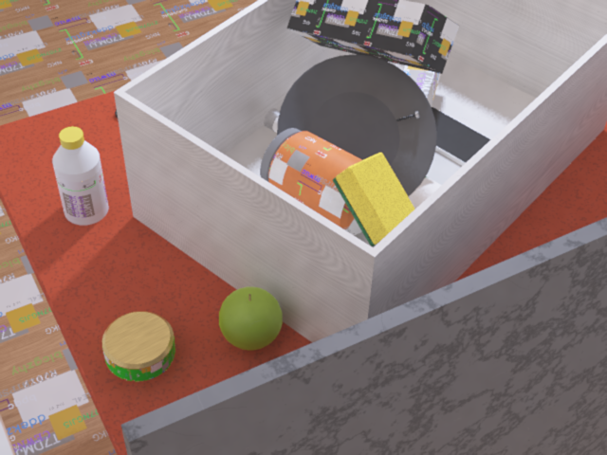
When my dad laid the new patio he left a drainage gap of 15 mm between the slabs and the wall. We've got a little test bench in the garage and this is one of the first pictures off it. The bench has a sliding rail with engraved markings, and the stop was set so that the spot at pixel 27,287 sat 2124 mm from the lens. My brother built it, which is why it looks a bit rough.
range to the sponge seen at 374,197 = 1075 mm
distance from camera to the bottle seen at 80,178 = 1262 mm
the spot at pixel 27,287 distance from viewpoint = 2124 mm
